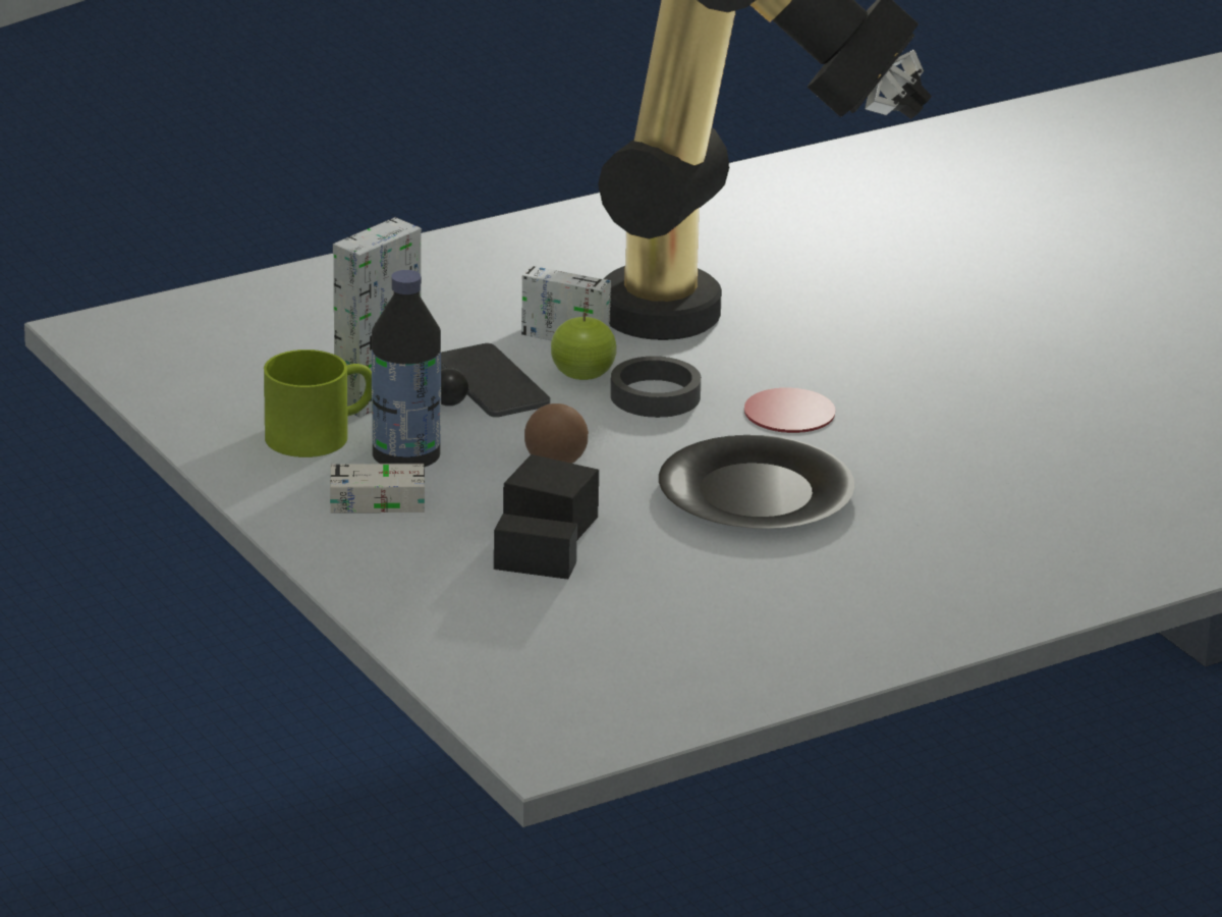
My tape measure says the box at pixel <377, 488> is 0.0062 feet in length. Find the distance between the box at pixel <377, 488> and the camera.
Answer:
Roughly 13.3 feet from the viewpoint.
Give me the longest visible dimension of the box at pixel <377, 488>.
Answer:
It looks closer to 0.3 feet, so I'd double-check that 0.0062 feet.
